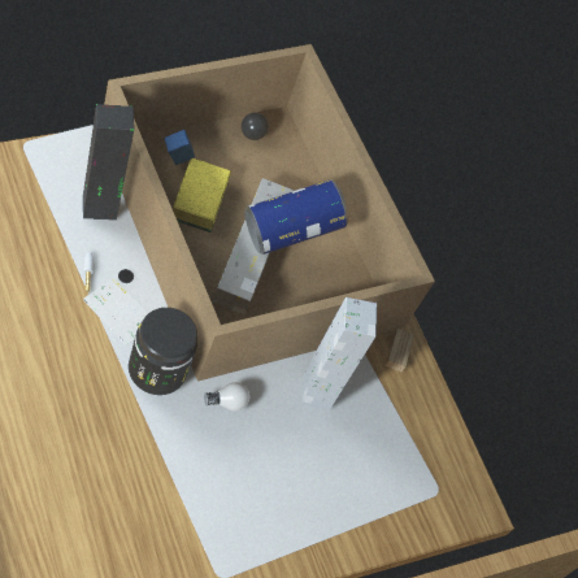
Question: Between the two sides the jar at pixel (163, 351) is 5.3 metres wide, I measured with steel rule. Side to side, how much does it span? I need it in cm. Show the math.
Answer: 5.3 metres can't be right, so I'll go by the picture.
Distance from the camera ~ 141.5 cm
Edge pixels: (134, 341), (191, 360)
Size in pixels = sqrt((191 - 134)**2 + (360 - 341)**2) = 60 px
Focal length ~ 1180 px
Physical size = distance from the camera * size in pixels / focal length = 141.5 * 60 / 1180 = 7.2 cm
